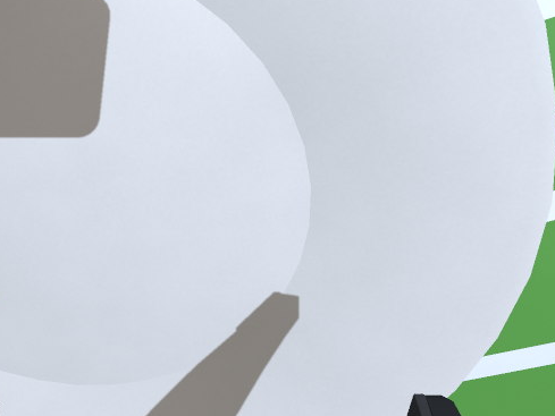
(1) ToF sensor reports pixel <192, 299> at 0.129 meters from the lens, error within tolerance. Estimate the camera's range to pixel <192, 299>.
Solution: 0.129 meters.
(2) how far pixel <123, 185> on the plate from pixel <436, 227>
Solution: 0.058 meters.
